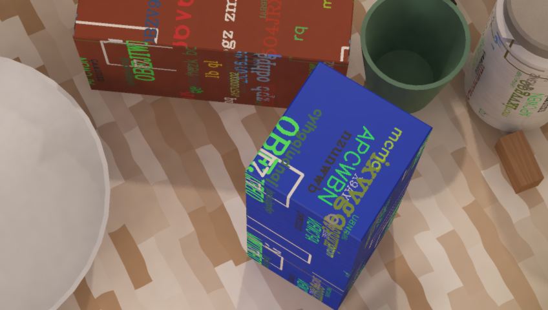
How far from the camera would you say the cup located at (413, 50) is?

About 86 centimeters

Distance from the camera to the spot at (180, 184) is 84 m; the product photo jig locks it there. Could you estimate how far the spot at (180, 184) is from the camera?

It looks closer to 84 centimeters, so I'd double-check that 84 m.

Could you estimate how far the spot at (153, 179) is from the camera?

About 84 centimeters

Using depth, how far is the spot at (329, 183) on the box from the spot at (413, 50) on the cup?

About 25 centimeters

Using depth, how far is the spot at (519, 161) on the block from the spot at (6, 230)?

About 34 centimeters

